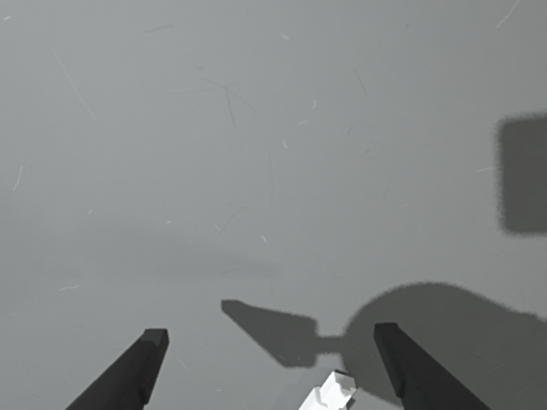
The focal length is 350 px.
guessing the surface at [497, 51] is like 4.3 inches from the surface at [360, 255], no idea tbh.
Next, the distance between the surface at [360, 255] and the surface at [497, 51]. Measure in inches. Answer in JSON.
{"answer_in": 3.5}
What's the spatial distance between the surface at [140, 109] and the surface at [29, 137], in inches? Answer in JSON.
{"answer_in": 1.7}
